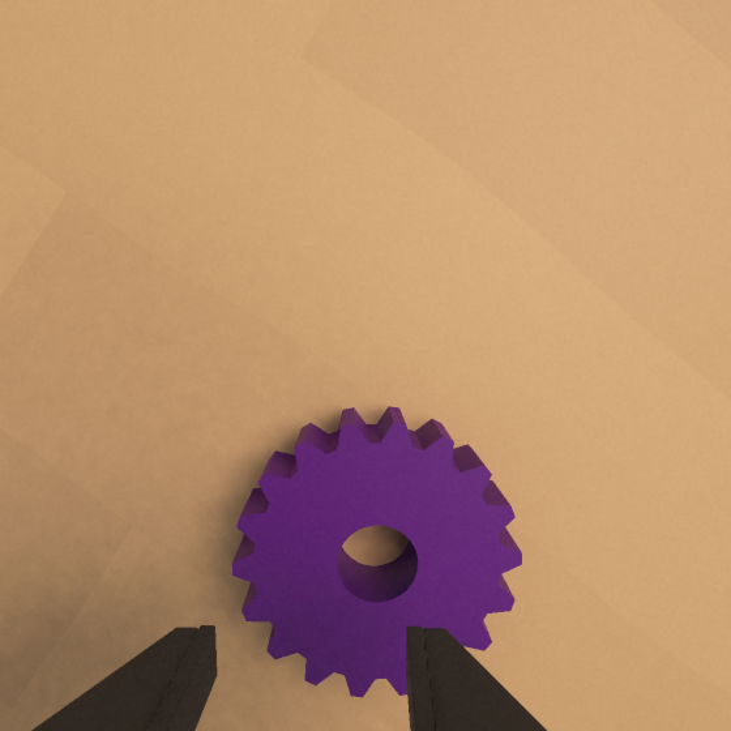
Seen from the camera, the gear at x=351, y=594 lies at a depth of 12 cm.
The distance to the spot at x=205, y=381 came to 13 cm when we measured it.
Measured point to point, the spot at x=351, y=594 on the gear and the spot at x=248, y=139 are 9 cm apart.
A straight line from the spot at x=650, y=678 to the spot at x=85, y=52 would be 18 cm long.
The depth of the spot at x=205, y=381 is 13 cm.
